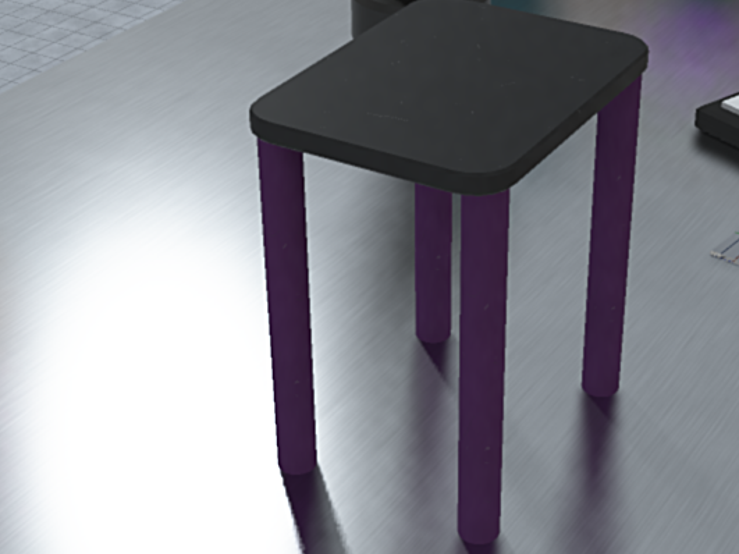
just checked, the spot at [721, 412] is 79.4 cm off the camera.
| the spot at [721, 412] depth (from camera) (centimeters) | 79.4 |
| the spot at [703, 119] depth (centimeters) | 106.5 |
